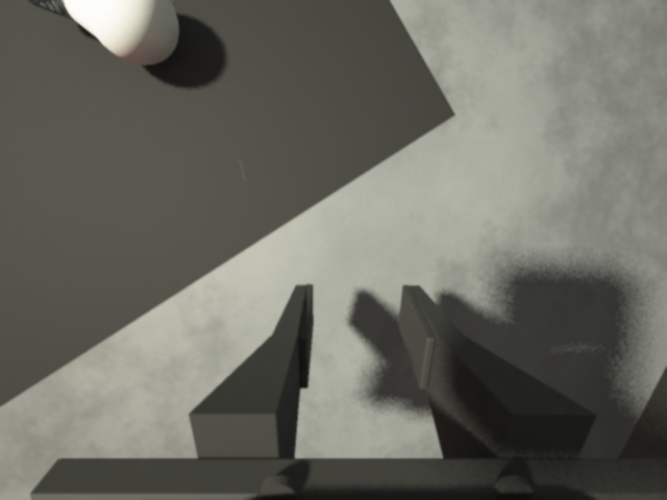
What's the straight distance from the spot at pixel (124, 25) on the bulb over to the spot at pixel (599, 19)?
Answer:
Approx. 205 millimetres.
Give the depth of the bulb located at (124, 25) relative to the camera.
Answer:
Approx. 106 millimetres.
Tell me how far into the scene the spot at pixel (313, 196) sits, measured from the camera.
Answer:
Approx. 141 millimetres.
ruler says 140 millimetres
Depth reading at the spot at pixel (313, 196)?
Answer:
140 millimetres.
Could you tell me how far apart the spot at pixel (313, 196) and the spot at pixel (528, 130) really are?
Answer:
Approx. 107 millimetres.
